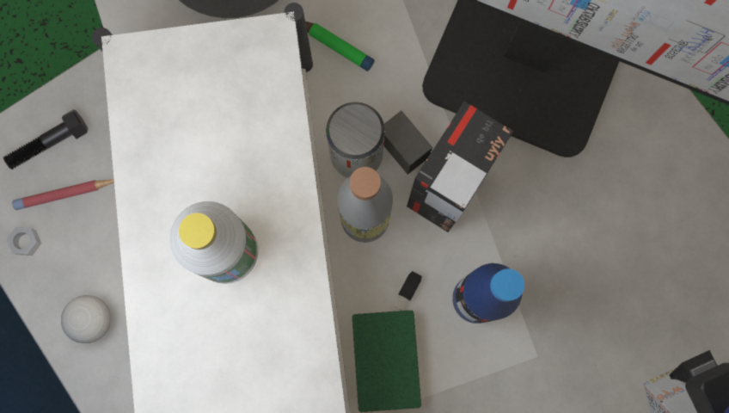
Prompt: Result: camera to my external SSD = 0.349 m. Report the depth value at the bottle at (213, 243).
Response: 0.729 m

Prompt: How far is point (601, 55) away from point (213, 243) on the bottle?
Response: 0.591 m

